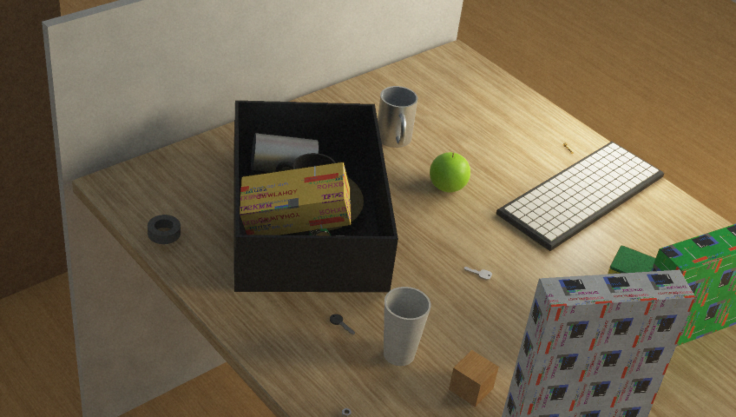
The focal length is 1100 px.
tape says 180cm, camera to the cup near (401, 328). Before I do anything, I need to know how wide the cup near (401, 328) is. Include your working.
Distance from the camera ≈ 180.0 cm (your figure)
Endpoints: (383, 325), (423, 327)
Size in pixels = √((423 − 383)² + (327 − 325)²) = 40 px
True size = distance from the camera × size in pixels ÷ focal length = 180.0 × 40 ÷ 1100 = 6.5 cm
